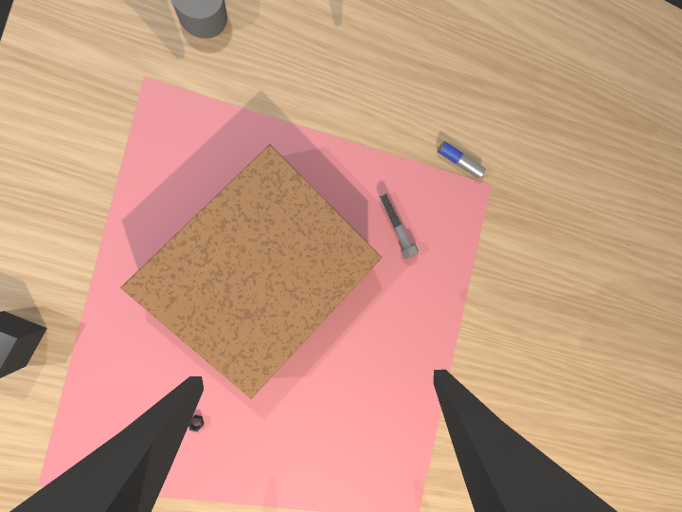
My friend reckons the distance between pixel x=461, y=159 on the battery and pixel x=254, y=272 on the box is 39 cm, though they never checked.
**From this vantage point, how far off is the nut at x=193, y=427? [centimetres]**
Depth: 26 centimetres.

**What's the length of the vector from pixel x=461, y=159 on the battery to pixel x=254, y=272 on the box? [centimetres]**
Approximately 19.5 centimetres.

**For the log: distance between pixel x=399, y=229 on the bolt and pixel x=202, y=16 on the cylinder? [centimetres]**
~20.8 centimetres

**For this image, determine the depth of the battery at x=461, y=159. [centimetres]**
It's about 29.2 centimetres away.

